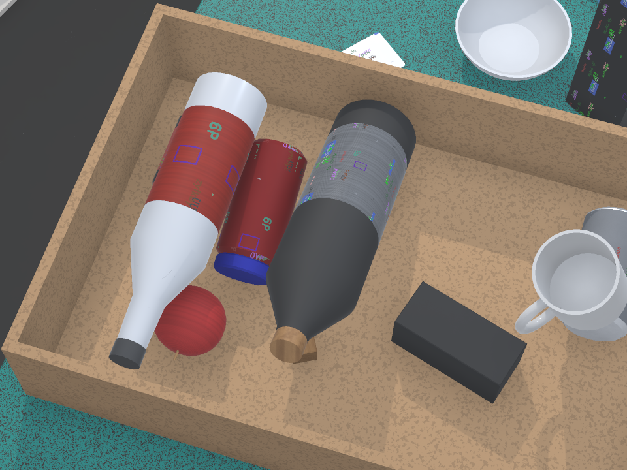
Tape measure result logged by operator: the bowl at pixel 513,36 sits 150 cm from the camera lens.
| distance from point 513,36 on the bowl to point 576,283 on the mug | 35.4 cm |
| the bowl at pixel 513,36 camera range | 150 cm |
